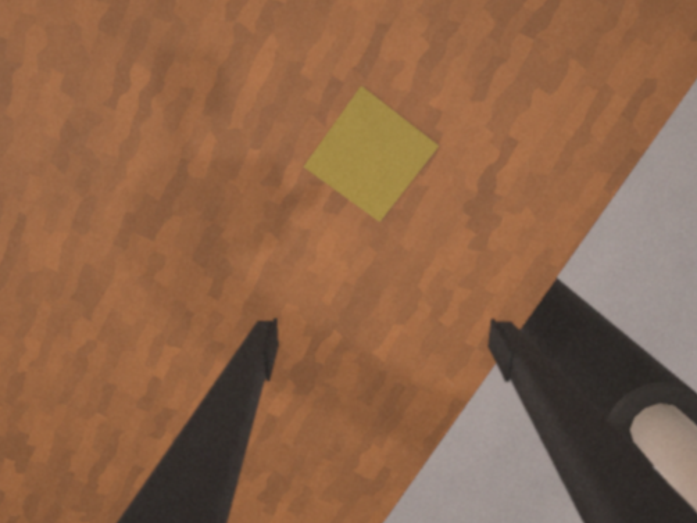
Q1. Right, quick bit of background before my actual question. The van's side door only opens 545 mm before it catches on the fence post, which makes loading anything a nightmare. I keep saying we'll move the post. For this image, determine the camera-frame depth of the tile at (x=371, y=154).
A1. about 379 mm

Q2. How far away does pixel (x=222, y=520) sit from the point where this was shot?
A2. about 84 mm

